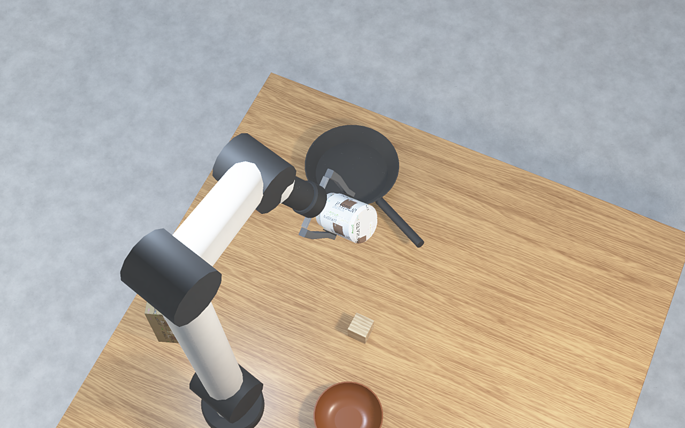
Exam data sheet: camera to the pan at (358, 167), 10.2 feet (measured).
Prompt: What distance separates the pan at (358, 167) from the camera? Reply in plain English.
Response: That's 10.2 feet.

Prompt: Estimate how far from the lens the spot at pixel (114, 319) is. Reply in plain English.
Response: The camera is 12.6 feet from the spot at pixel (114, 319).

